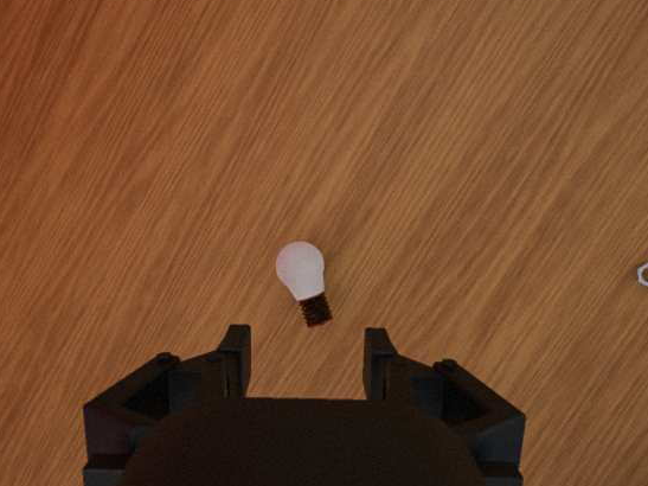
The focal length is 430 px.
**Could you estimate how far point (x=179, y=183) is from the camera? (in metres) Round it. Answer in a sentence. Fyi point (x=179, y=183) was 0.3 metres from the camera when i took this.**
The camera is separated from point (x=179, y=183) by 0.3 metres.

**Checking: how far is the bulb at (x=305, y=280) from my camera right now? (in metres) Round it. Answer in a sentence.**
Seen from the camera, the bulb at (x=305, y=280) lies at a depth of 0.26 metres.

